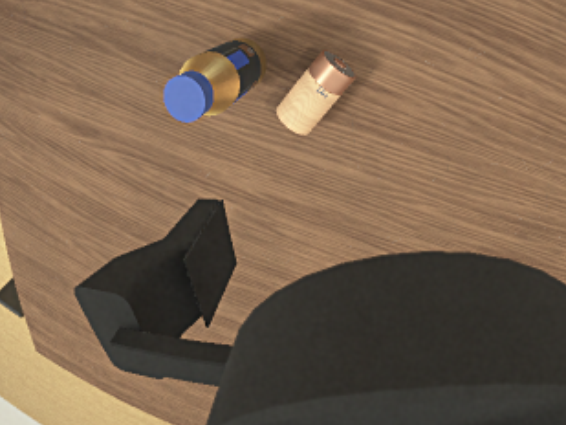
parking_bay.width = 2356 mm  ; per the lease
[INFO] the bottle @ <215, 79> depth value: 261 mm
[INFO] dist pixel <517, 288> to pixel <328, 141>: 314 mm
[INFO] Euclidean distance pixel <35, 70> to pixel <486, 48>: 456 mm
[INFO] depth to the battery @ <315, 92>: 301 mm
